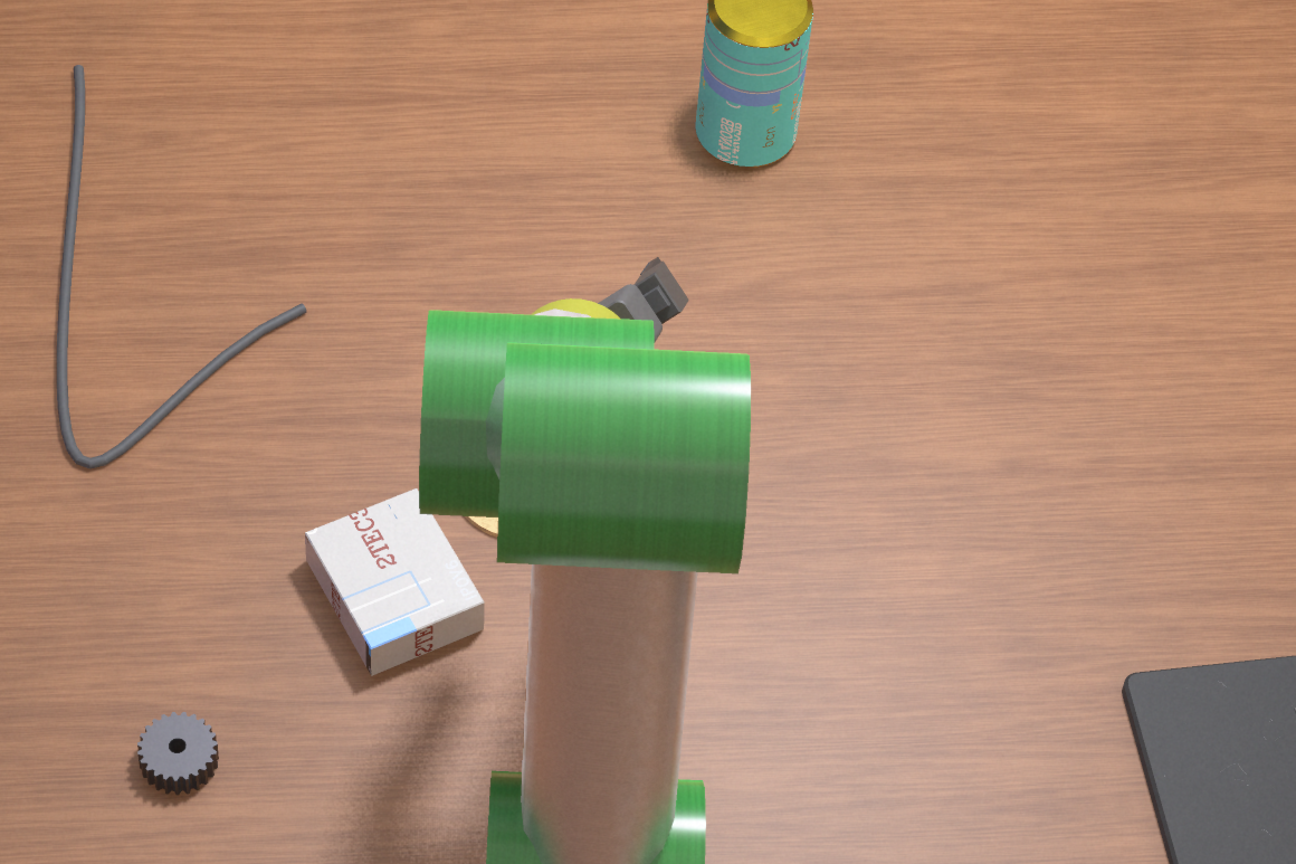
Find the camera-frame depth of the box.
About 1.93 m.
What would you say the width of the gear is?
About 0.04 m.
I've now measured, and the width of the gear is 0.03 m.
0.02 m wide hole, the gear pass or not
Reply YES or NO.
NO.
